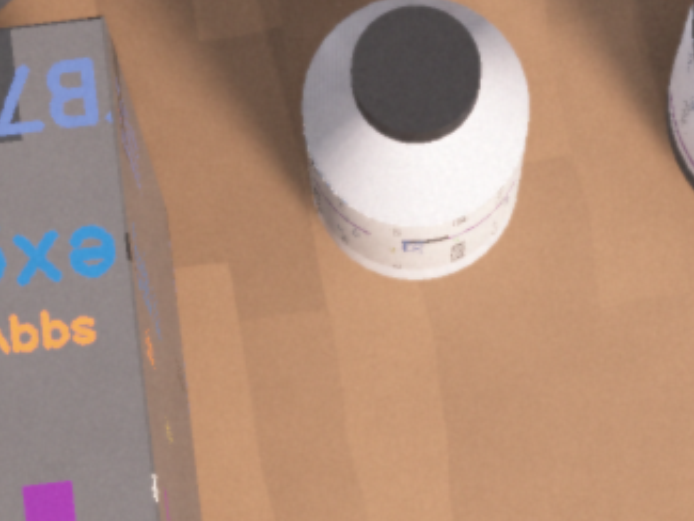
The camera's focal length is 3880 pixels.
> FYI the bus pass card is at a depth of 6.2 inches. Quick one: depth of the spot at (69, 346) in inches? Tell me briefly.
31 inches or so.
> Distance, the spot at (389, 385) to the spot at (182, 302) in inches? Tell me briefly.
It's about 2 inches.
